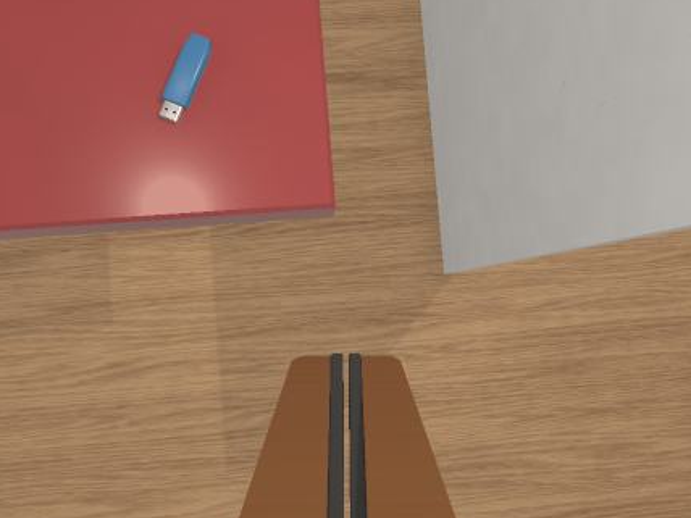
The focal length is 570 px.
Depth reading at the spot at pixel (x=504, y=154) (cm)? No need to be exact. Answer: 71 centimetres
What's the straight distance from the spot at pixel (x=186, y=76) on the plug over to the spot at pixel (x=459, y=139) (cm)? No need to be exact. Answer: 72 centimetres
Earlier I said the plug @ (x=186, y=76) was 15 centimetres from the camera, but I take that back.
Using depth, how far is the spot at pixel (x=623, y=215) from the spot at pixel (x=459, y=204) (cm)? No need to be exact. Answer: 48 centimetres
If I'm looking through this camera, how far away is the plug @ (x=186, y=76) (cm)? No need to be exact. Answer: 24 centimetres
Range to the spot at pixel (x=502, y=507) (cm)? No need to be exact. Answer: 104 centimetres
